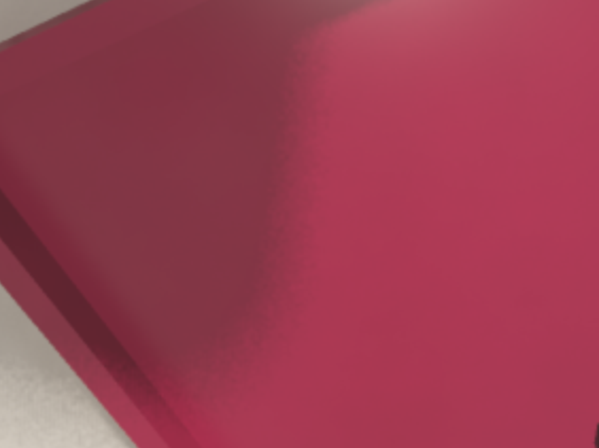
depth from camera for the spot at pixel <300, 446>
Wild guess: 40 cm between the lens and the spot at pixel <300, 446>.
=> 18.7 cm
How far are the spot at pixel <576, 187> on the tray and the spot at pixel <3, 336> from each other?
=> 13.2 cm
